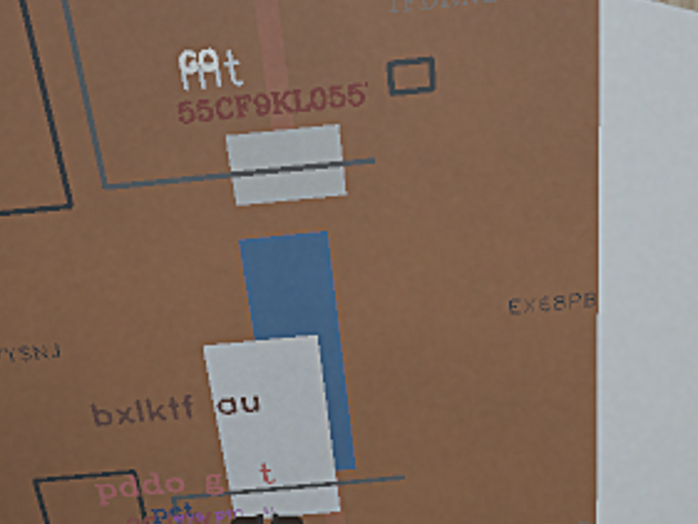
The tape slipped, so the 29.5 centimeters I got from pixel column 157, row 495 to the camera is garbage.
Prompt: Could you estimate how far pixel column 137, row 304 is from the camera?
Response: 21.3 centimeters

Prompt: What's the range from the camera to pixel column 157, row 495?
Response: 23.7 centimeters

